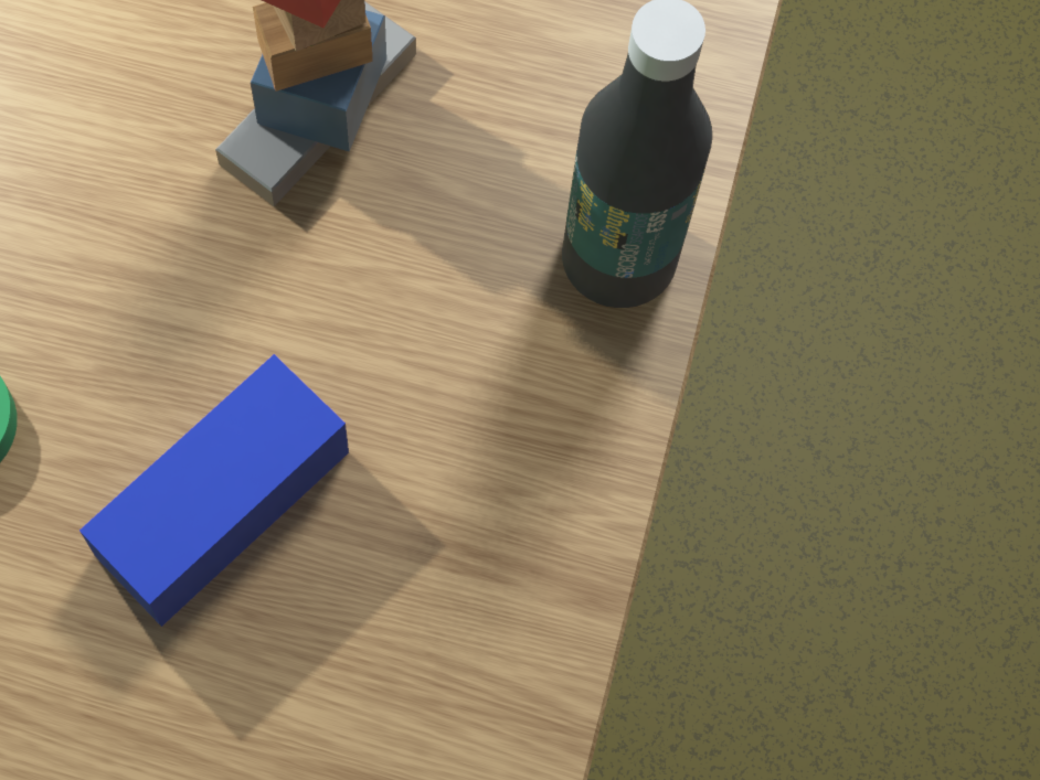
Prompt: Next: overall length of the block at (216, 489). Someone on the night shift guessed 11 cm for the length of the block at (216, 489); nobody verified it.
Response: 13.1 cm

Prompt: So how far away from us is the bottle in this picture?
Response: 88.9 cm

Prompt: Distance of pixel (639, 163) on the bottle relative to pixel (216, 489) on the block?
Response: 25.3 cm

